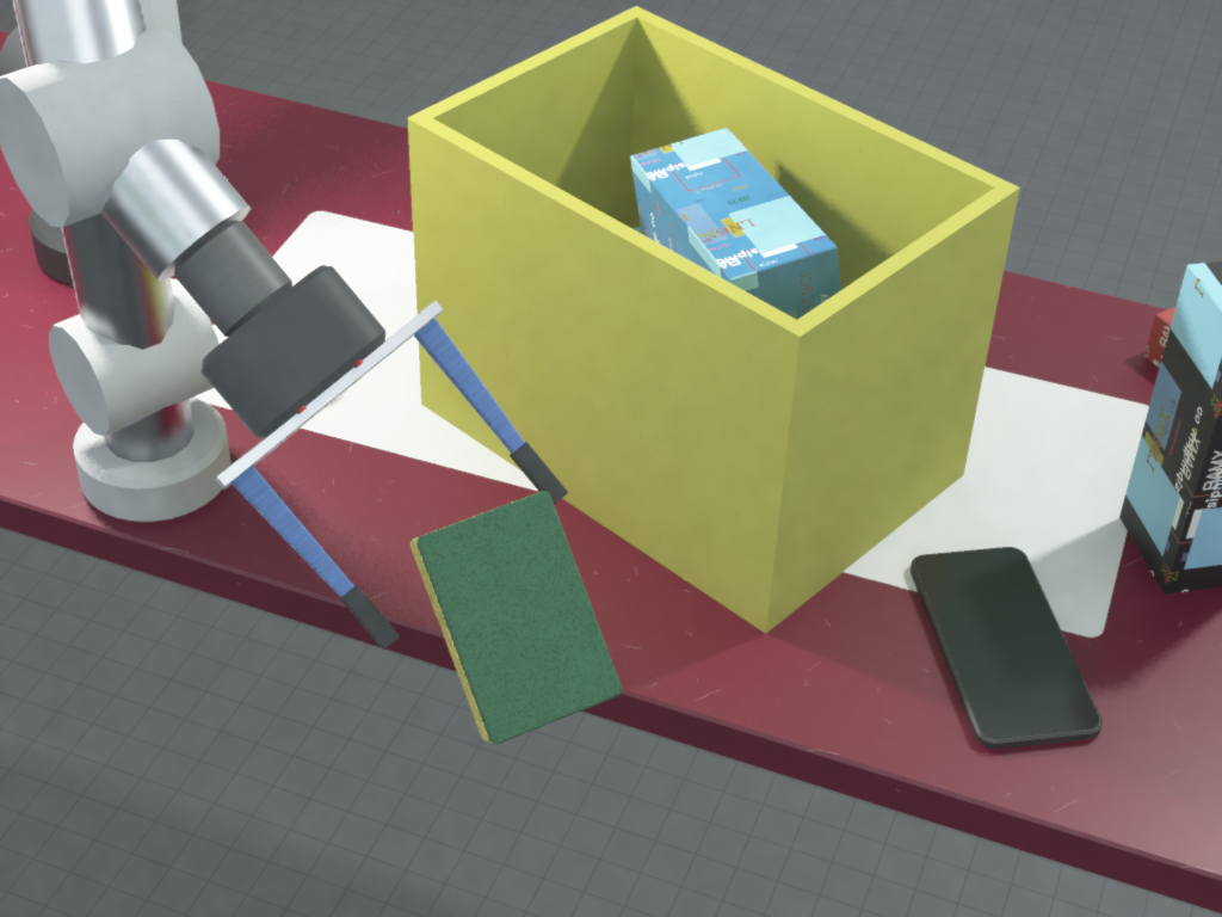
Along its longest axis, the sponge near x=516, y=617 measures 10.3 cm.
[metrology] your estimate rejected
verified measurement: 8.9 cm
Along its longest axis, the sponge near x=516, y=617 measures 8.9 cm.
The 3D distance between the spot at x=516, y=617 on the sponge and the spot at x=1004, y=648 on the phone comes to 30.7 cm.
